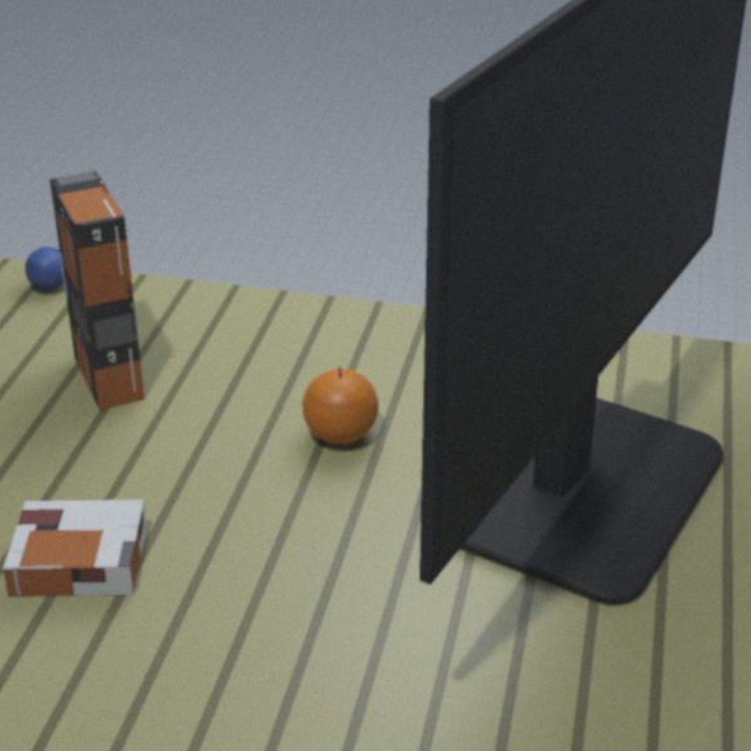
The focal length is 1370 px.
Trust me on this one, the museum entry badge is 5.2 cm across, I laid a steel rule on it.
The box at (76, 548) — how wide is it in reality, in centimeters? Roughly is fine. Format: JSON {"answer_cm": 9}
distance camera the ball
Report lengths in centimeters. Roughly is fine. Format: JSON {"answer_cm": 128}
